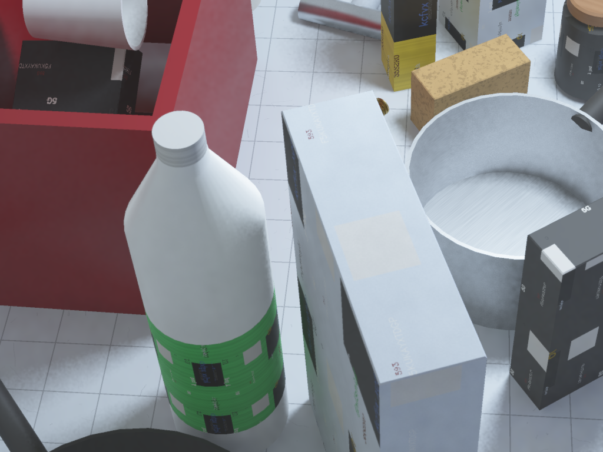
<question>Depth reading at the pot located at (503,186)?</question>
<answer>1.097 m or so.</answer>
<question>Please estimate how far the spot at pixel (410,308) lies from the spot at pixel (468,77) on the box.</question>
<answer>Around 0.494 m, point to point.</answer>
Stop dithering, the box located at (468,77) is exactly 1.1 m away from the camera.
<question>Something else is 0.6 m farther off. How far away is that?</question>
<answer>It works out to 1.7 m.</answer>
